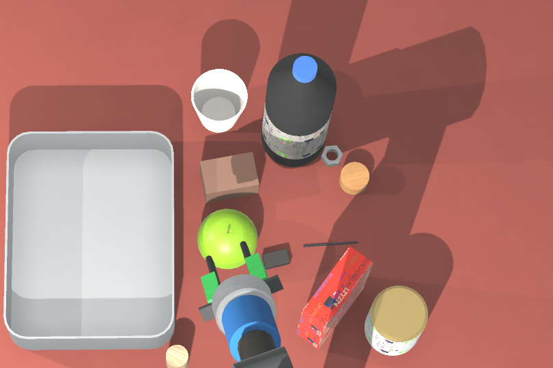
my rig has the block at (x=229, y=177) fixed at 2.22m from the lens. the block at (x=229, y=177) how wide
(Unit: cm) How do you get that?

Depth = 222.0 cm (your figure)
Endpoints: (202, 182), (256, 172)
Size in pixels = sqrt((256 - 202)^2 + (182 - 172)^2) = 55 px
Focal length: about 2120 px
Real size = depth * size in pixels / focal length = 222.0 * 55 / 2120 = 5.8 cm
